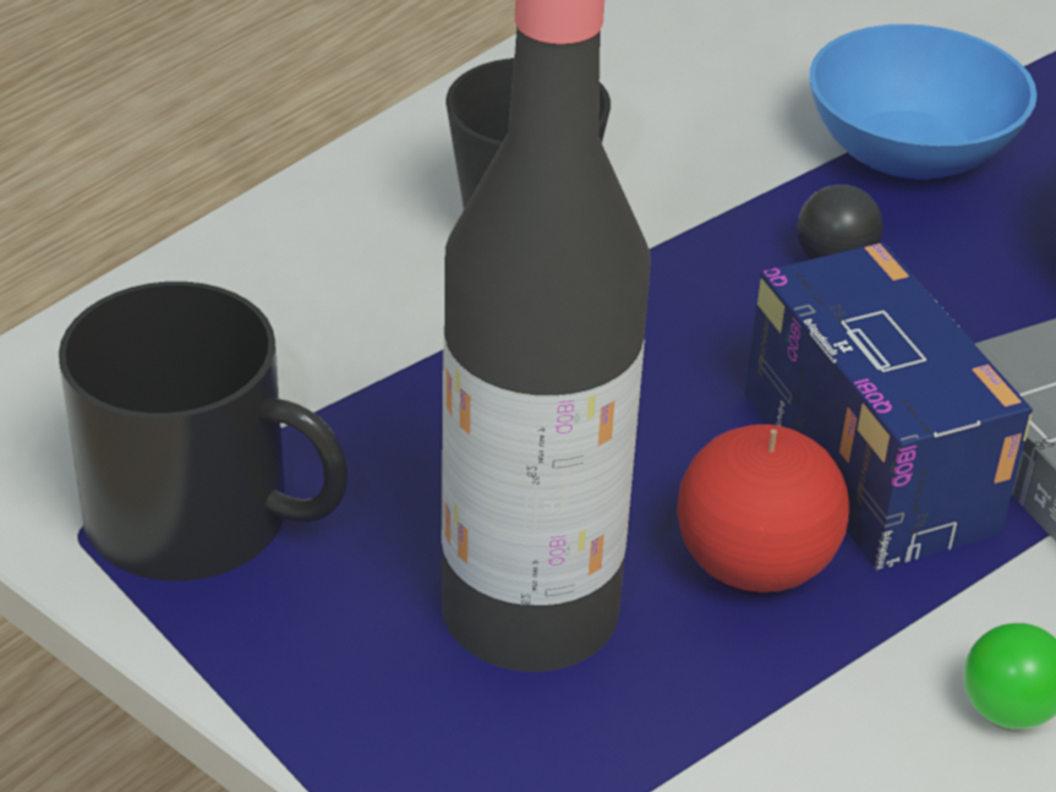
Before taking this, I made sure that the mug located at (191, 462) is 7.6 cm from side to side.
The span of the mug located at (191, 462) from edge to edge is 7.6 cm.
